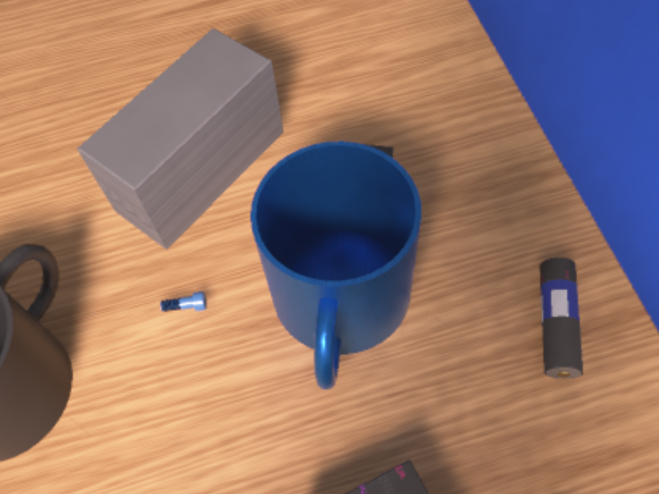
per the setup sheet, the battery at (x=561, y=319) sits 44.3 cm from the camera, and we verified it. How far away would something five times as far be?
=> That comes to 221.5 cm.
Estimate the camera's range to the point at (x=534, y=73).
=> The depth is 149 cm.
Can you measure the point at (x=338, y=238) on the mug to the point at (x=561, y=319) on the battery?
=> I get 16.4 cm.
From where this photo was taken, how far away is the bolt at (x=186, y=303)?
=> The depth is 47.5 cm.
